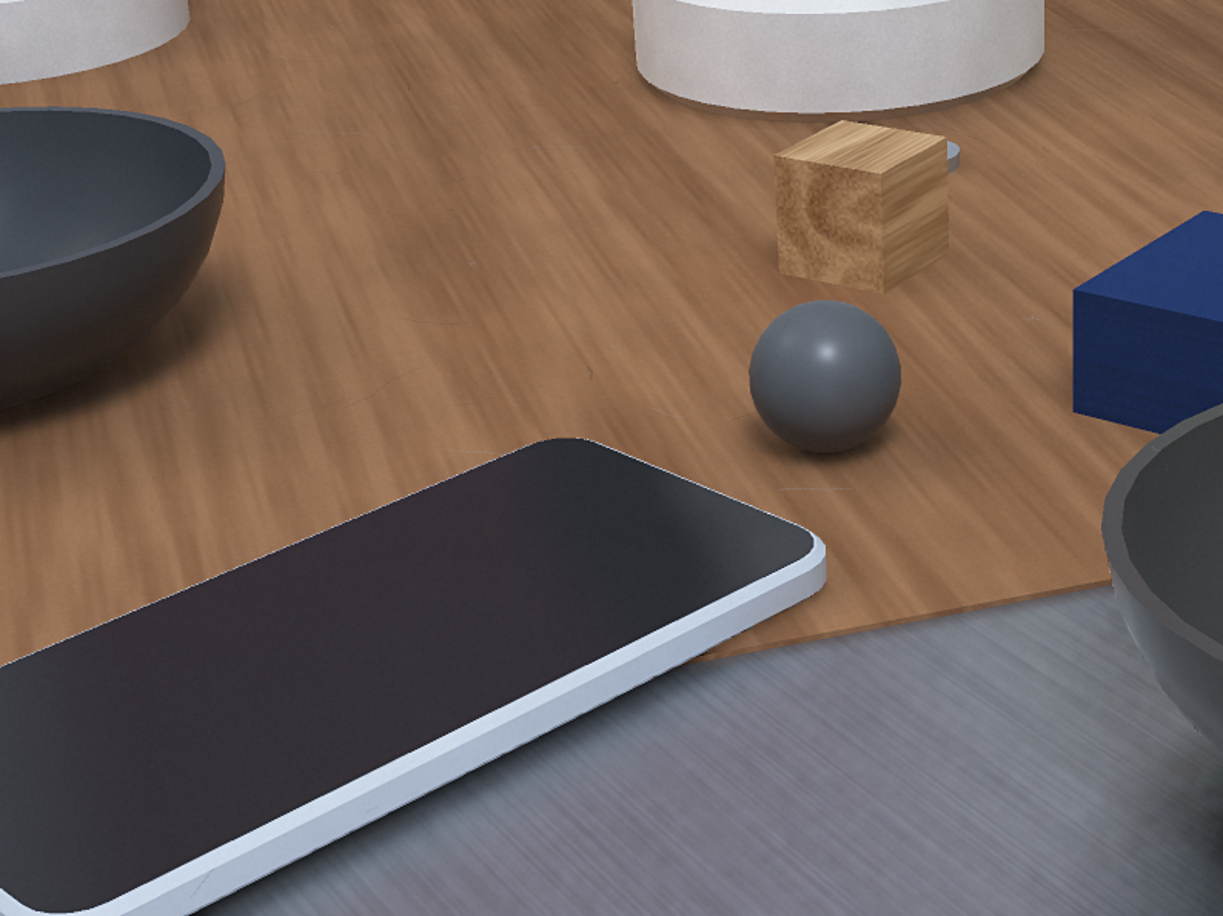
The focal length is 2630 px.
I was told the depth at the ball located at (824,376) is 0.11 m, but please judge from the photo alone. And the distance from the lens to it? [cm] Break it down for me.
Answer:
True size ≈ 2.9 cm
Edge pixels: (749, 376), (900, 376)
Size in pixels = 900 − 749 = 151 px
Distance from the camera = focal length × true size ÷ size in pixels = 2630 × 2.9 ÷ 151 = 50.5 cm
